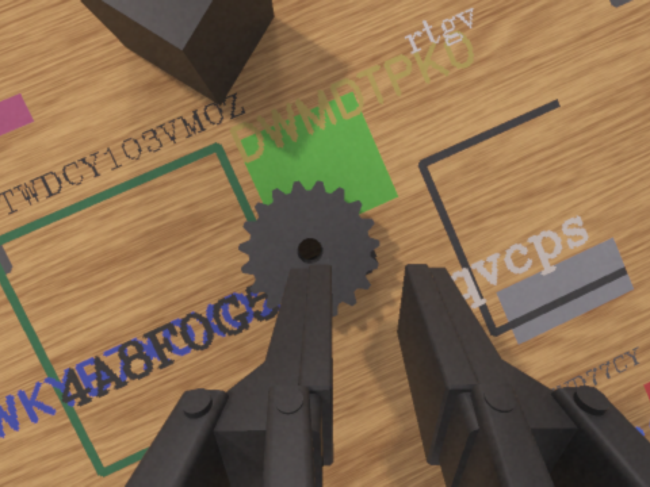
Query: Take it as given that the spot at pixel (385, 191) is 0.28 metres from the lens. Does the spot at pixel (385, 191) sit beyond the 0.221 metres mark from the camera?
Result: Yes.
